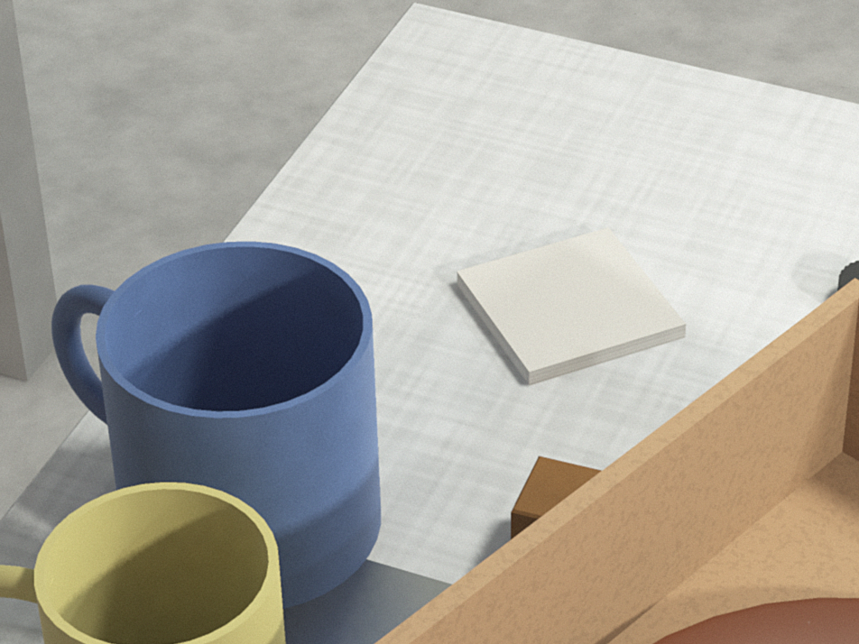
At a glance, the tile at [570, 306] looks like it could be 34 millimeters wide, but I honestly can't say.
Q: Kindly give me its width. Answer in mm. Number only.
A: 68
